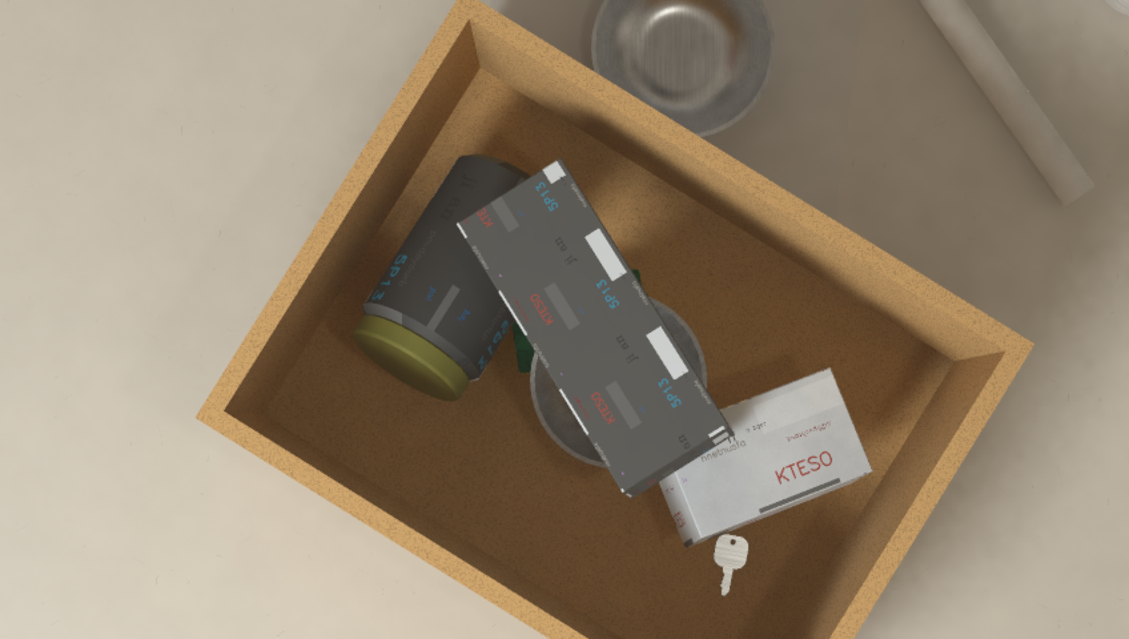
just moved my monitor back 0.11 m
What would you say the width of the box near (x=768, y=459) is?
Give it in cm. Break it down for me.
Depth ≈ 171.0 cm
Edge pixels: (737, 404), (779, 510)
Size in the image = √((779 − 737)² + (510 − 404)²) = 114 px
Focal length ≈ 2750 px
Actual size = depth × size in the image / focal length = 171.0 × 114 / 2750 = 7.1 cm
